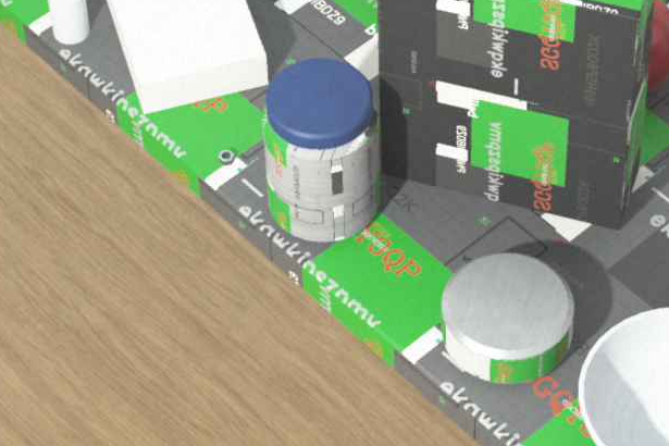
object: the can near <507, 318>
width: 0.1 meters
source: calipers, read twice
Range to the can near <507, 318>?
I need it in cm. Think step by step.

Real size = 10.0 cm, as given
Edge pixels: (442, 318), (572, 318)
Apparent size = 572 - 442 = 130 px
Focal length ≈ 2560 px
Distance from the camera = focal length * real size / apparent size = 2560 * 10.0 / 130 = 196.9 cm
